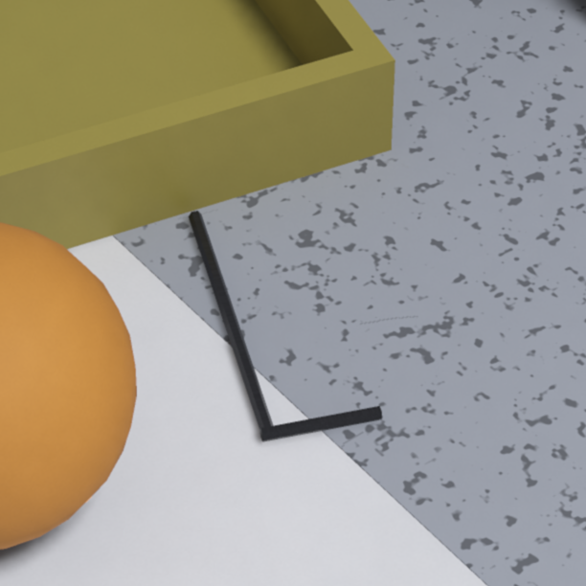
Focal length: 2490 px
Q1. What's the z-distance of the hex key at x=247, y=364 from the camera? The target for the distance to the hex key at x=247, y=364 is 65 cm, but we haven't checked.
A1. Approximately 58.9 cm.

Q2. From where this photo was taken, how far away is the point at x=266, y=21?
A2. Looks like 68.2 cm.

